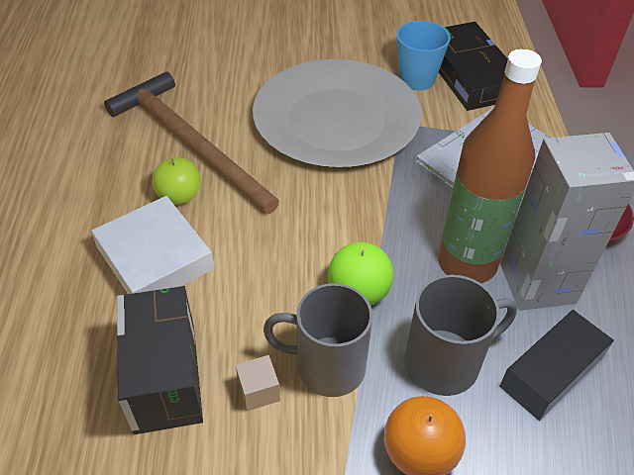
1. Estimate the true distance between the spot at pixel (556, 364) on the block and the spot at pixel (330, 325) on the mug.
24.4 cm
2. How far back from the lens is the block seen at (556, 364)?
73 cm
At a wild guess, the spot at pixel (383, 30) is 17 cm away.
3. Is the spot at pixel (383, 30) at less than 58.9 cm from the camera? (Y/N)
N
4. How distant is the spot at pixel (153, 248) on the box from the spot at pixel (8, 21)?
64.2 cm
